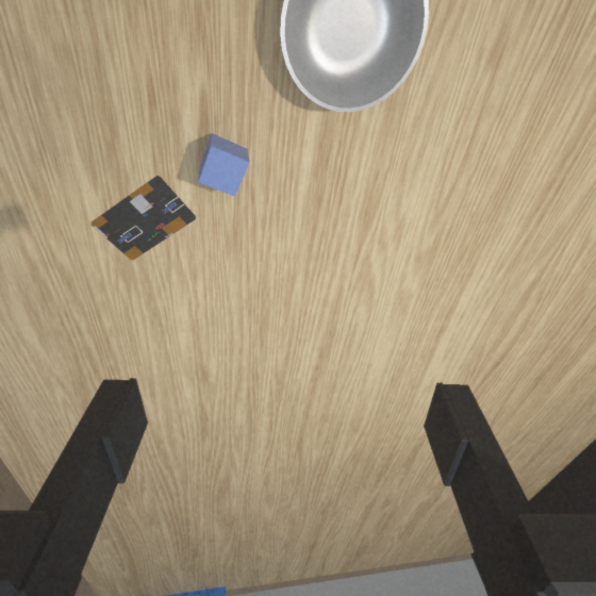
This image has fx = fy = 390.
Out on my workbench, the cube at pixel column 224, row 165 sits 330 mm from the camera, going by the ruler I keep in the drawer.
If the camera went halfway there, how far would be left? 165 mm
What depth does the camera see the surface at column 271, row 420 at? about 642 mm
